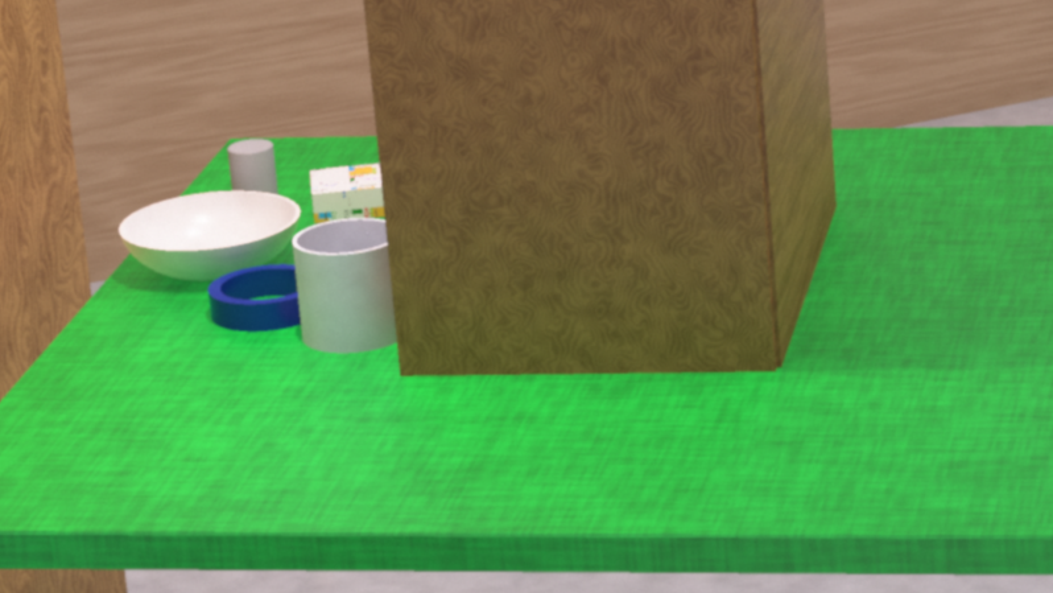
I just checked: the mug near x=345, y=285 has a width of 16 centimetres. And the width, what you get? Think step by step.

Real size = 16.0 cm (given)
Answer: 16.0 cm
